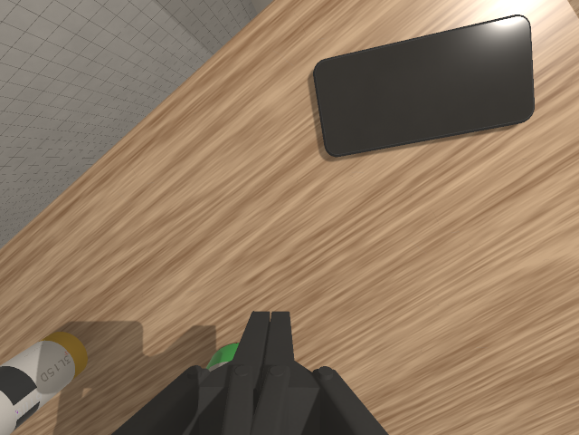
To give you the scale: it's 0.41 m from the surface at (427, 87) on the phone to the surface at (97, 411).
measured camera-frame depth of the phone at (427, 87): 0.21 m
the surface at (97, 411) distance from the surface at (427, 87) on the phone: 0.41 m
